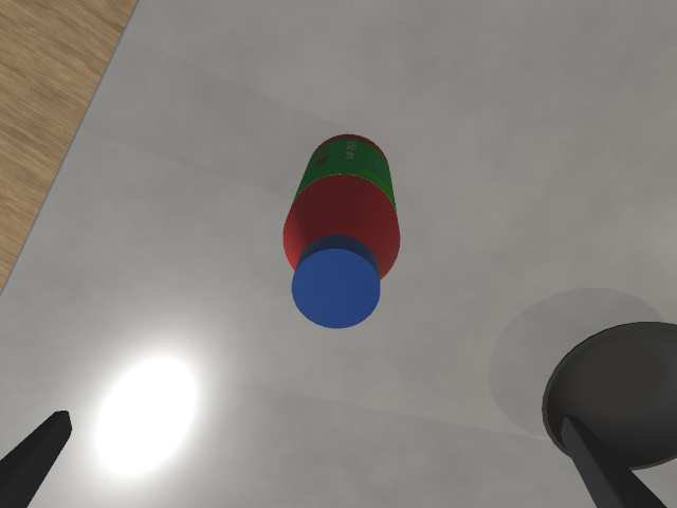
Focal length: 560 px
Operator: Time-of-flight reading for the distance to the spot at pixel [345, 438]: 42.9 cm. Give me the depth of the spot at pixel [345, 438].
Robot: 42.9 cm.
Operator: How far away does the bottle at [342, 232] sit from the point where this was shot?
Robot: 21.3 cm.
